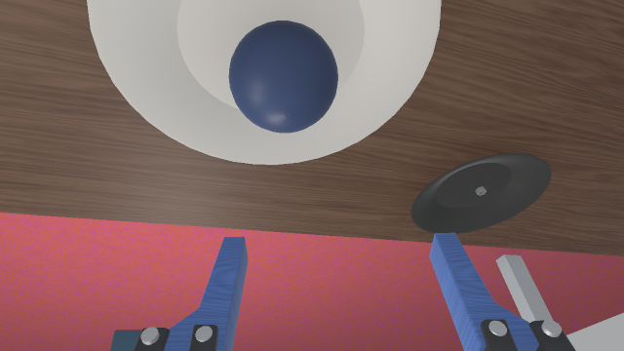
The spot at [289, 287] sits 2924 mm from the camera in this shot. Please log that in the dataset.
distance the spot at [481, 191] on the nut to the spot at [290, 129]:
339 mm
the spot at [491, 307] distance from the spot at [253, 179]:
337 mm
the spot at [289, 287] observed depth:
2924 mm
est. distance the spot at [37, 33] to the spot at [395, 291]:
3297 mm
